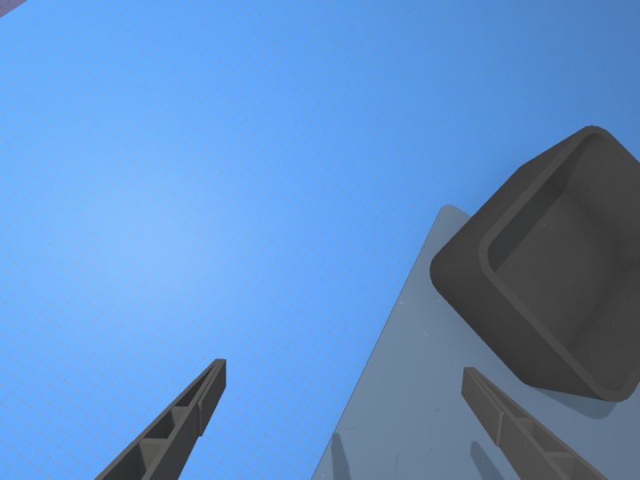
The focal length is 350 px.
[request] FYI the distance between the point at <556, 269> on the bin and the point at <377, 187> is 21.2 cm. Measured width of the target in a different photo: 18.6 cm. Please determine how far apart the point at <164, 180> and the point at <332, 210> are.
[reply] 15.9 cm
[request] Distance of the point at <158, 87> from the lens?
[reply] 33.9 cm
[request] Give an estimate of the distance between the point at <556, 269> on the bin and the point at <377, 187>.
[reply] 21.2 cm
